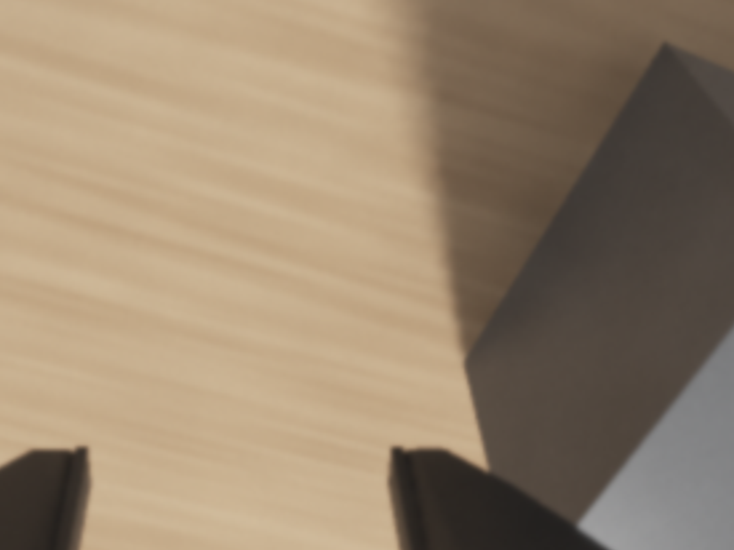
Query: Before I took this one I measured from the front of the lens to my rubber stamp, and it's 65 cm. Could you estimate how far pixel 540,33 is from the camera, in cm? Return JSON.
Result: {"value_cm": 12.5}
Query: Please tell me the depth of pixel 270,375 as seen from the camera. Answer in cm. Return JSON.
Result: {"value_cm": 14.7}
